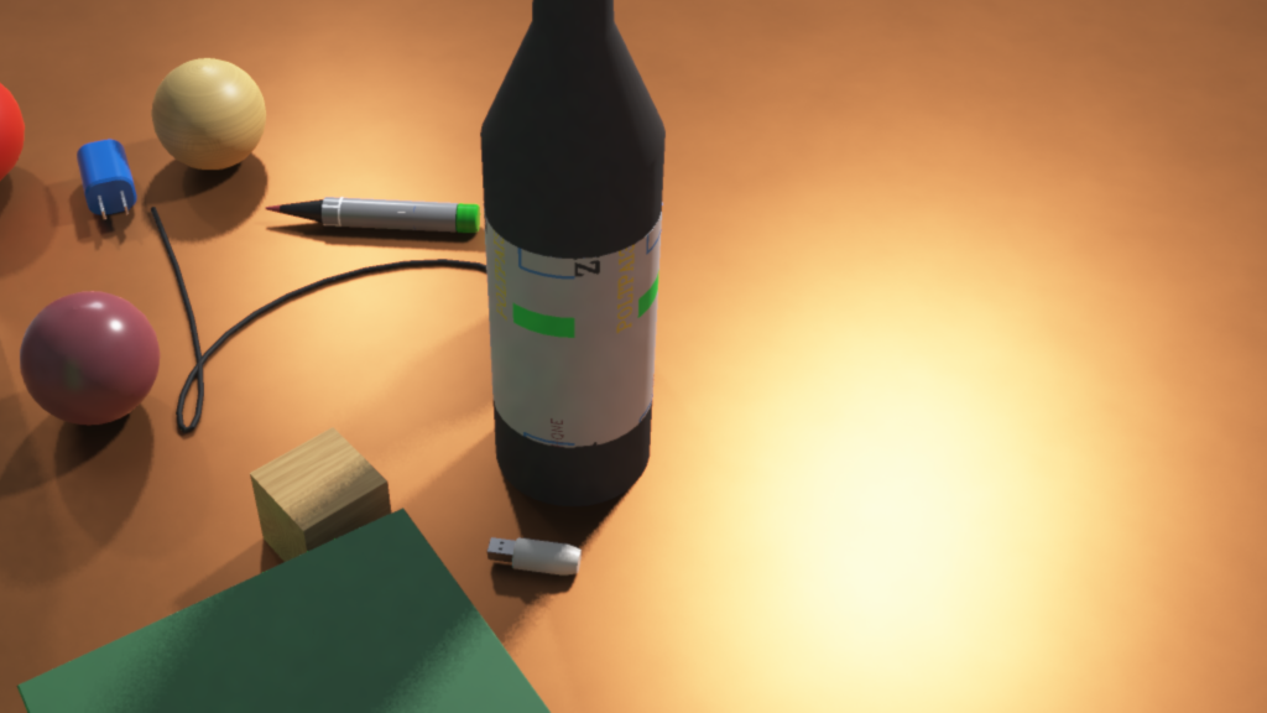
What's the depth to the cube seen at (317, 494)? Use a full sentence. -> The z-distance from the camera to the cube seen at (317, 494) is 63.7 cm.
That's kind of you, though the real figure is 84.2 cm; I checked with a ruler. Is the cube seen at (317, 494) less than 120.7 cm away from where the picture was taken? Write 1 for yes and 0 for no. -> 1
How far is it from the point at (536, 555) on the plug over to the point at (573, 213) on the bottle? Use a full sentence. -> A straight line from the point at (536, 555) on the plug to the point at (573, 213) on the bottle would be 22 cm long.
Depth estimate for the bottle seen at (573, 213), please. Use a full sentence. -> The distance from the camera to the bottle seen at (573, 213) is 76.7 cm.
